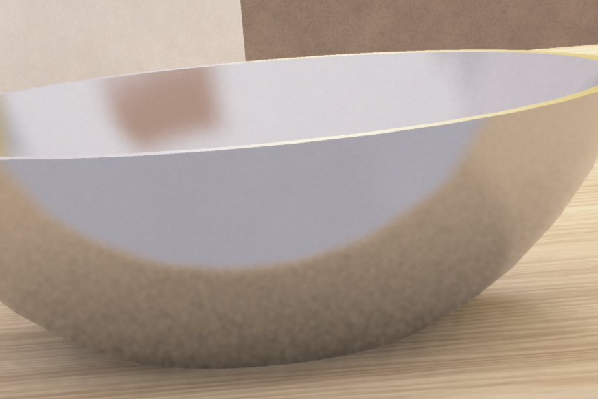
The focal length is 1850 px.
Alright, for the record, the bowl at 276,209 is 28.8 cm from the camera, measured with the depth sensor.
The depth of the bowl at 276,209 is 28.8 cm.
